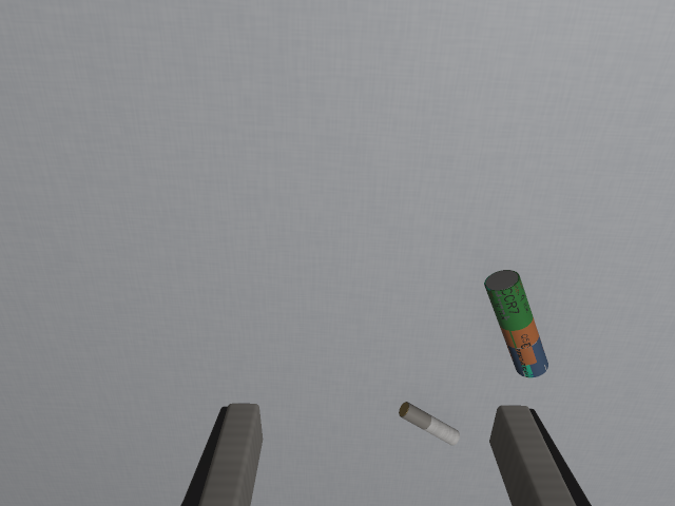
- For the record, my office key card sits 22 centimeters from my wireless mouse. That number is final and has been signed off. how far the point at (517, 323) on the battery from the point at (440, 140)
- 10.5 centimeters
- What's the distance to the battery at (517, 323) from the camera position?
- 23.2 centimeters
